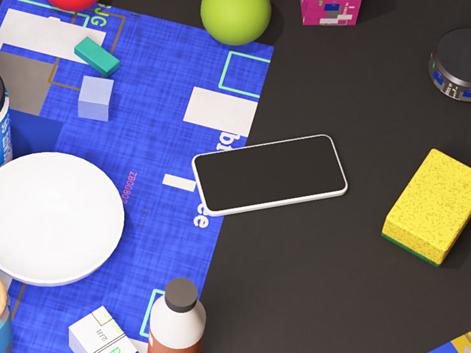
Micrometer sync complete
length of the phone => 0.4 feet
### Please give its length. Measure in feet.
0.4 feet.

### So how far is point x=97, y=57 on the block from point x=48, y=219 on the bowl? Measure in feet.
Approximately 0.5 feet.

